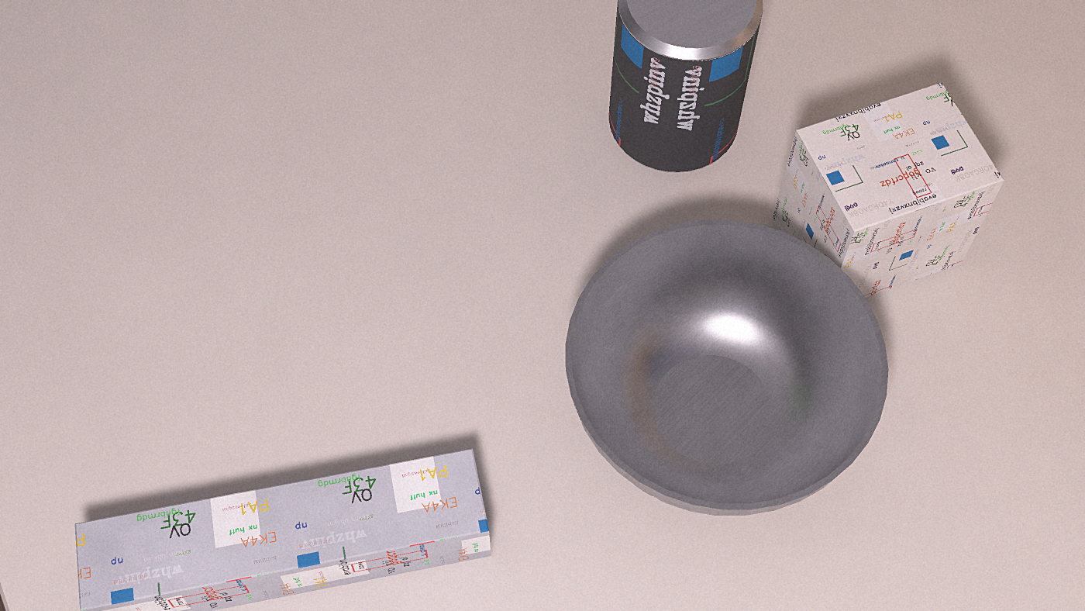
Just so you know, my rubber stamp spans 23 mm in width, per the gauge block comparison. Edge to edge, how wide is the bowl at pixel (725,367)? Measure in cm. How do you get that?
Distance ≈ 70.1 cm
Edges: (566, 367), (887, 367)
Size in pixels = 887 - 566 = 321 px
Focal length ≈ 1470 px
True size = distance * size in pixels / focal length = 70.1 * 321 / 1470 = 15.3 cm
